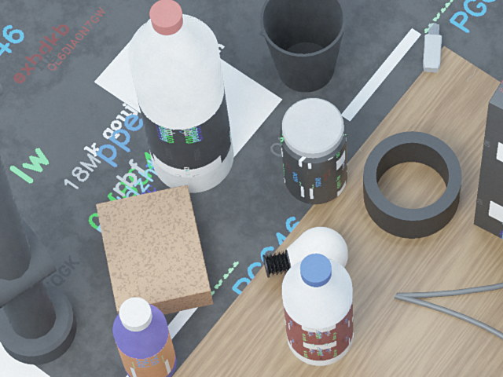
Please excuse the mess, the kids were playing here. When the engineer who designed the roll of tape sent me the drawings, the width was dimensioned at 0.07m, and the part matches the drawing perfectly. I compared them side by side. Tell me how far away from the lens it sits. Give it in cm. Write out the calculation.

Physical size: about 7.0 cm (from the question)
Opposite edges: (363, 184), (460, 184)
Size in pixels = 460 - 363 = 97 px
Focal length: about 1960 px
Distance = focal length * physical size / size in pixels = 1960 * 7.0 / 97 = 141.4 cm
